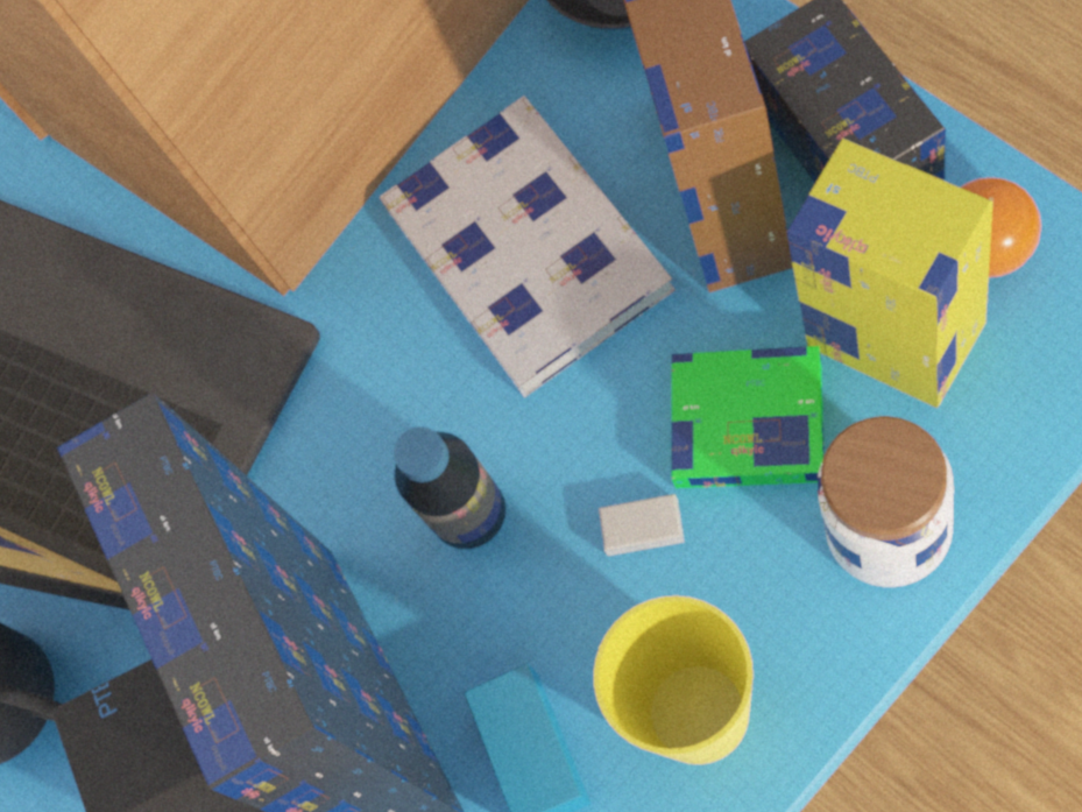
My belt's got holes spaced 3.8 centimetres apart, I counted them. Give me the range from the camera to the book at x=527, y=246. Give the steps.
Actual size ≈ 12.3 cm
Edge pixels: (452, 298), (600, 190)
Size in pixels = sqrt((600 - 452)^2 + (298 - 190)^2) = 183 px
Focal length ≈ 1790 px
Distance = focal length * actual size / size in pixels = 1790 * 12.3 / 183 = 120.3 cm
